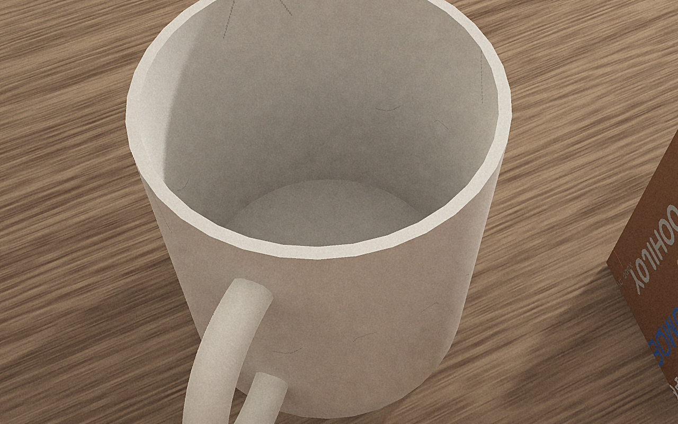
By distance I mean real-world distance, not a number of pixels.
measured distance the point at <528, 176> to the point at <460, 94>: 8.6 centimetres
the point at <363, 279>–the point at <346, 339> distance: 2.9 centimetres
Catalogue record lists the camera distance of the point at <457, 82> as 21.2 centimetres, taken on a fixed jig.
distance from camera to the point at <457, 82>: 21.2 centimetres
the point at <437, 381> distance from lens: 24.6 centimetres
